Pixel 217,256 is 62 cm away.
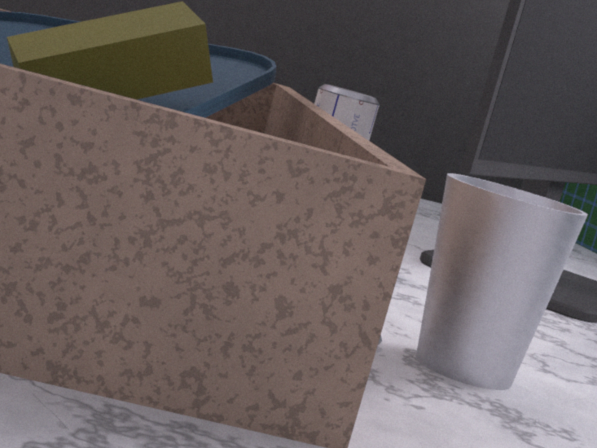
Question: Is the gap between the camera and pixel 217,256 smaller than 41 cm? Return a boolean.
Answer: False

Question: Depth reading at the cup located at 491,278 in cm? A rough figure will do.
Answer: 85

